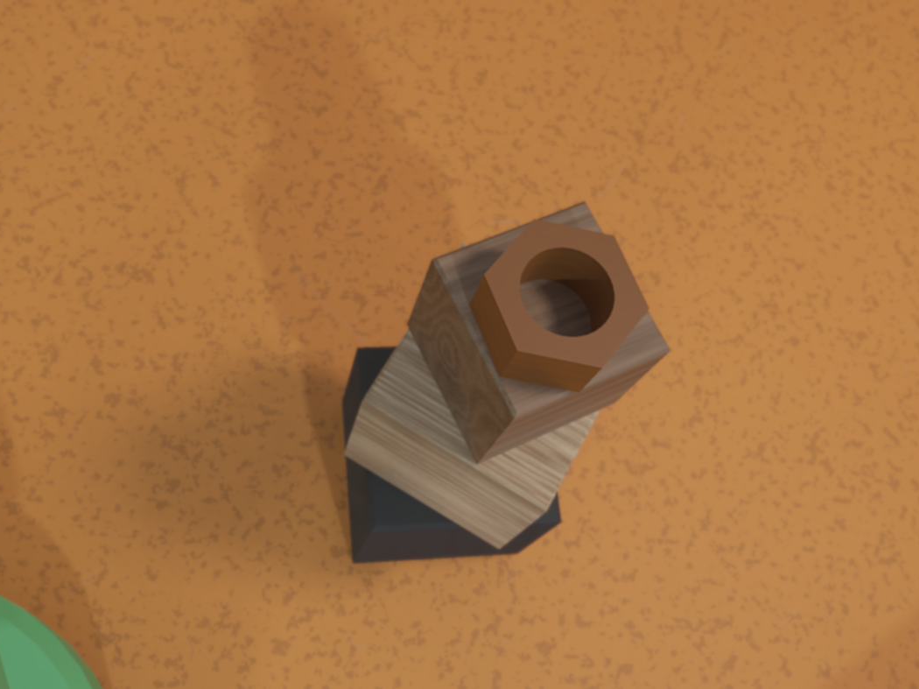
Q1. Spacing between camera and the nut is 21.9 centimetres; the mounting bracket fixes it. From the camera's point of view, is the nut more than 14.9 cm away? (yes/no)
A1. Yes

